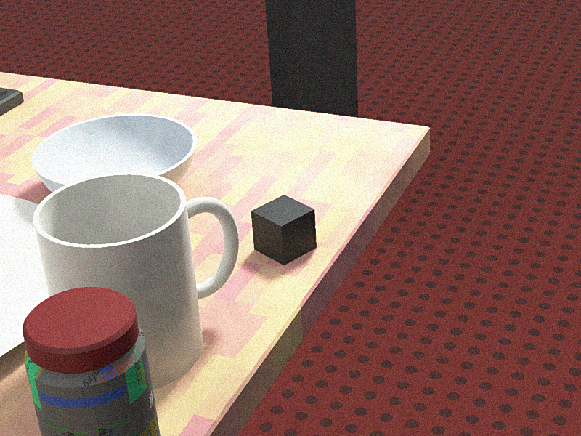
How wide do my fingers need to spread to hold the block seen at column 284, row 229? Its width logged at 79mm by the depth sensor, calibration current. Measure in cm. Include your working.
Physical size = 7.9 cm (from the question)
So the width is 7.9 cm.
